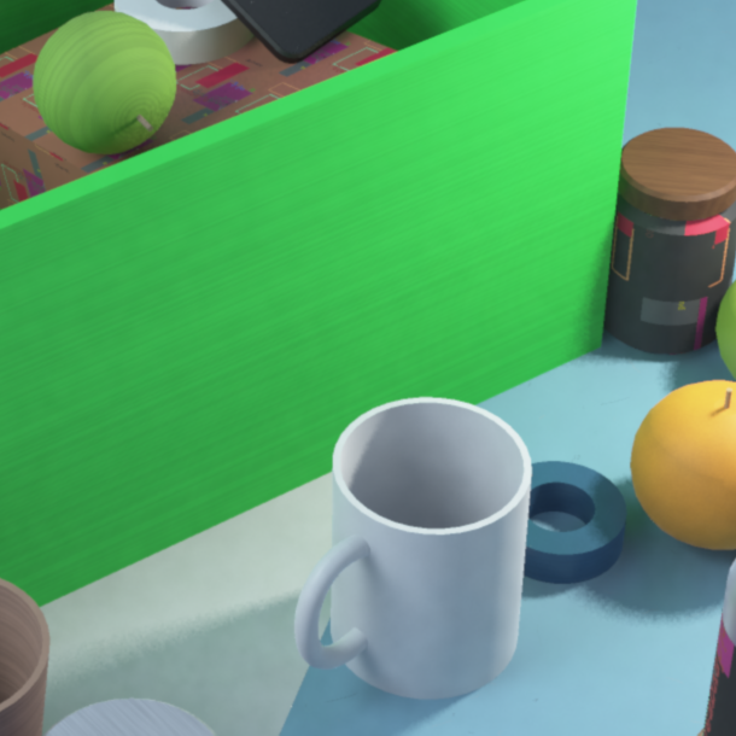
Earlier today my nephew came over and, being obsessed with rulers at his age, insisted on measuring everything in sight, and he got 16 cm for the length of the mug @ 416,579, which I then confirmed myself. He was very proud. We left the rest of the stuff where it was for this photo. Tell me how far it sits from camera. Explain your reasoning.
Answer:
Physical span: about 16.0 cm (as stated)
Opposite edges: (390, 692), (460, 402)
Span in the image = sqrt((460 - 390)^2 + (692 - 402)^2) = 298 px
Focal length: about 2520 px
Distance from the camera = focal length * physical span / span in the image = 2520 * 16.0 / 298 = 135.3 cm
